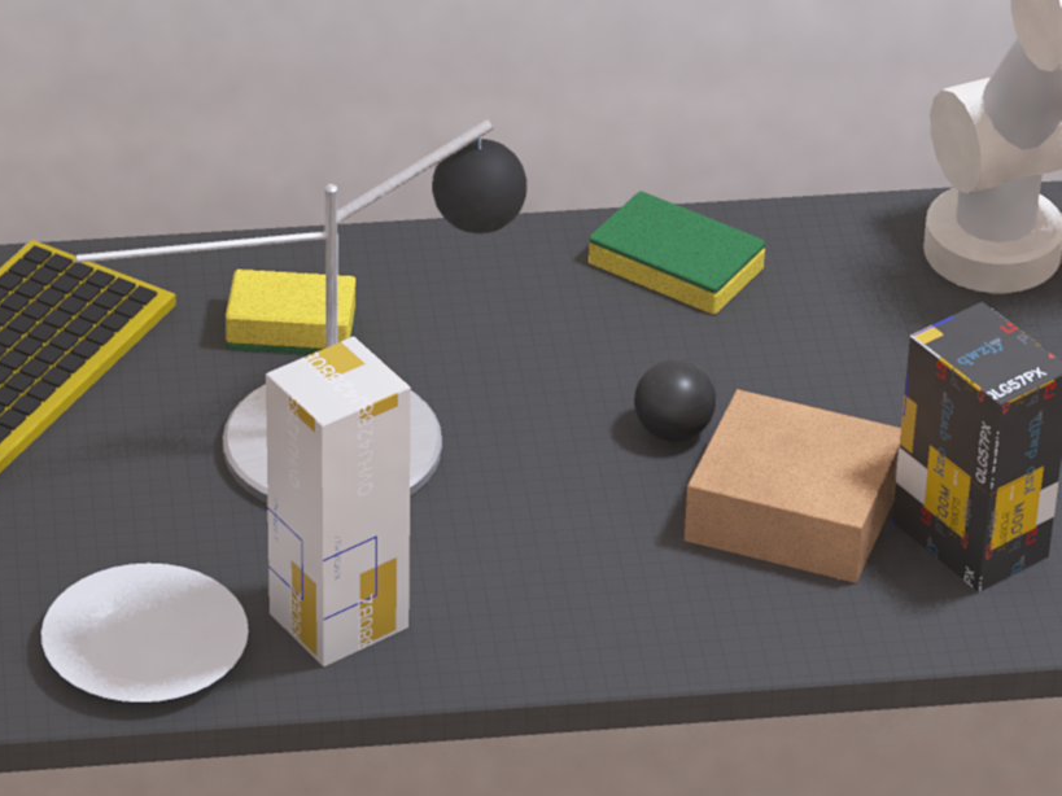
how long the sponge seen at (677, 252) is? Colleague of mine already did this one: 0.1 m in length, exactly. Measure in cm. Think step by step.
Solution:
Actual span ≈ 10.0 cm (given)
So the length is 10.0 cm.
